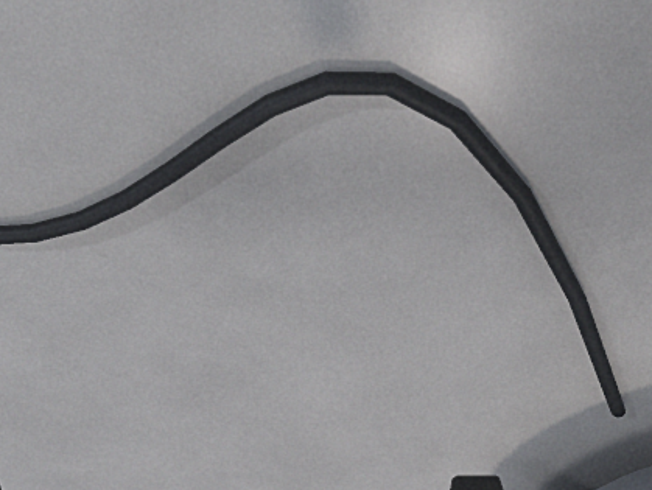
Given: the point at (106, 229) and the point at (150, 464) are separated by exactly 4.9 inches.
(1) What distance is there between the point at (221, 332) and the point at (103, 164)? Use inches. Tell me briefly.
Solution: It comes to 2.6 inches.
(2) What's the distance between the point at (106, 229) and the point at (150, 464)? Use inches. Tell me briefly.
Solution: I'll go with the given 4.9 inches.
